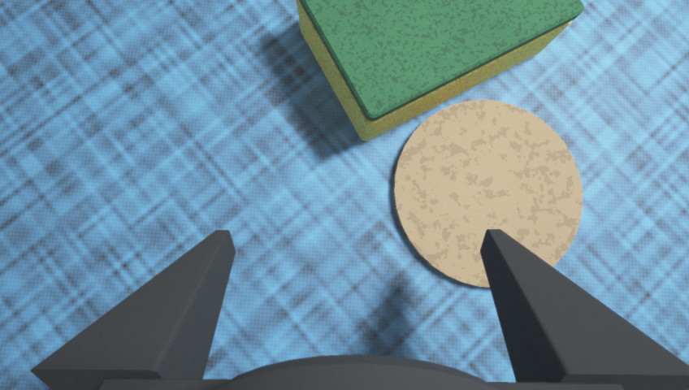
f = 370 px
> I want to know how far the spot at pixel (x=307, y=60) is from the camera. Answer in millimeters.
About 176mm
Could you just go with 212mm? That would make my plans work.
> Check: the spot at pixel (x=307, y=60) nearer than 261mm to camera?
Yes
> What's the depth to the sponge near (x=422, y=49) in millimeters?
About 143mm
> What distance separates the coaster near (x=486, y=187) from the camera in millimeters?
About 166mm
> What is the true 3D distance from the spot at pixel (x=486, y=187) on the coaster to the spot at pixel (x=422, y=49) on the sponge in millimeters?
About 67mm
